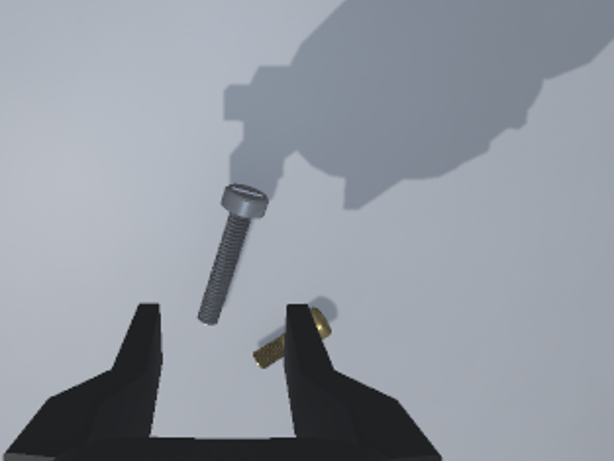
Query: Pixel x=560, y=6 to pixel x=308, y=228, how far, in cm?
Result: 12.2
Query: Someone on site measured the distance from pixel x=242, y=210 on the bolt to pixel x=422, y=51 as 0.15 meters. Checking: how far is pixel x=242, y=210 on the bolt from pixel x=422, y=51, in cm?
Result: 15
